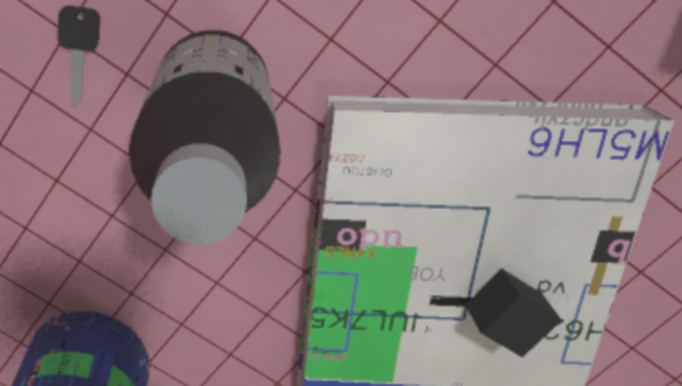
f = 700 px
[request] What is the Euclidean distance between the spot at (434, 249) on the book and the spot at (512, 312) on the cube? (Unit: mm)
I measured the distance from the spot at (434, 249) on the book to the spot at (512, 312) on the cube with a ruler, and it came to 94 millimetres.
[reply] 94
